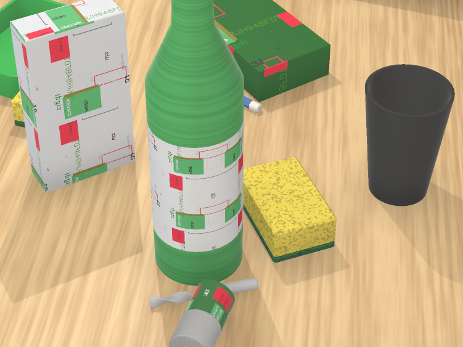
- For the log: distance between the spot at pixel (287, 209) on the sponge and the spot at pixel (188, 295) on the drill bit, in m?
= 0.114
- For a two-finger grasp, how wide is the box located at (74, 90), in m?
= 0.098
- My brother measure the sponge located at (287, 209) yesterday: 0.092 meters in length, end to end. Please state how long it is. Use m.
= 0.092
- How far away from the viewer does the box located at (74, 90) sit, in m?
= 0.932
